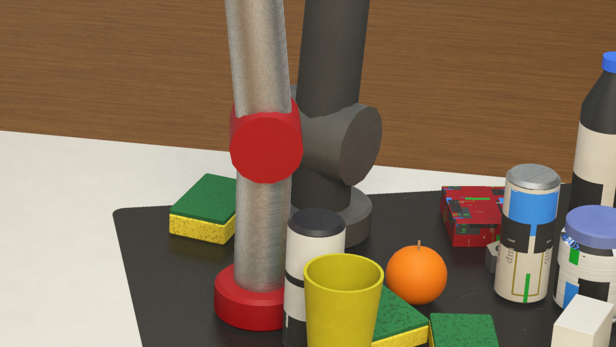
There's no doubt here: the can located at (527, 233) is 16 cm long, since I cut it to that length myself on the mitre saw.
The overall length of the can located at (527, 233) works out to 16 cm.
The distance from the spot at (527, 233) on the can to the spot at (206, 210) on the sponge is 39 cm.
